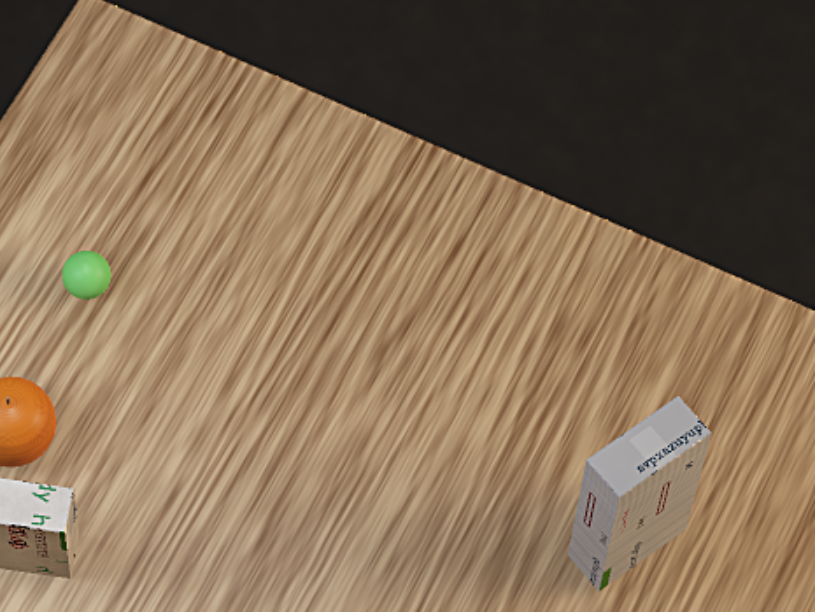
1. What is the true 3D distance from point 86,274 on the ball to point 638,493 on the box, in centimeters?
50 cm
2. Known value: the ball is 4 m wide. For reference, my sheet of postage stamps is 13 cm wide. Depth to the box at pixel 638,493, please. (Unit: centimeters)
249 cm
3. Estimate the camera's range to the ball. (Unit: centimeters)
272 cm
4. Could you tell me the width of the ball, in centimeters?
About 4 cm, going by the photo. Is 4 m a typo?
